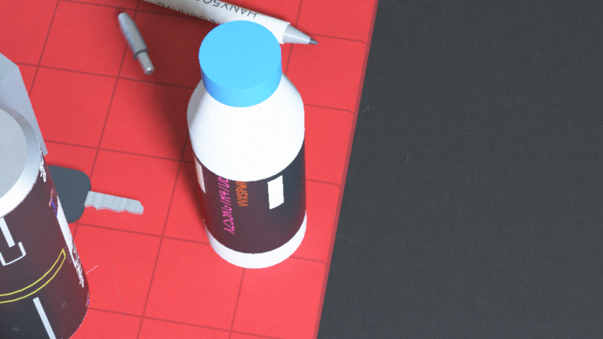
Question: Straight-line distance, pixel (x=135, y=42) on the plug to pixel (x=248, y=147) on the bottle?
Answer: ~16 cm.

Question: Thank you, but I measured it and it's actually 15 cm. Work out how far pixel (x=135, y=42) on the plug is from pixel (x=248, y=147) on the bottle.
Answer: 15 cm.

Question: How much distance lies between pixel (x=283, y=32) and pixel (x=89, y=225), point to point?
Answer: ~12 cm.

